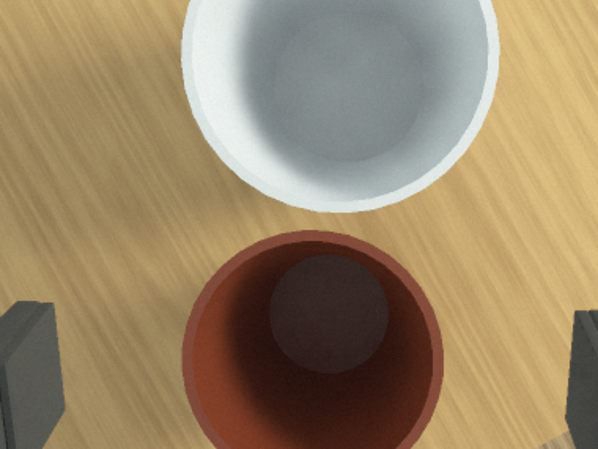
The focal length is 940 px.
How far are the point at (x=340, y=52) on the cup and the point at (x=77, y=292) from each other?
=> 135 millimeters
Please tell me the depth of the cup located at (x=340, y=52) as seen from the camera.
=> 348 millimeters
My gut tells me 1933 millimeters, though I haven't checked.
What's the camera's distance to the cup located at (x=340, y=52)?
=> 348 millimeters
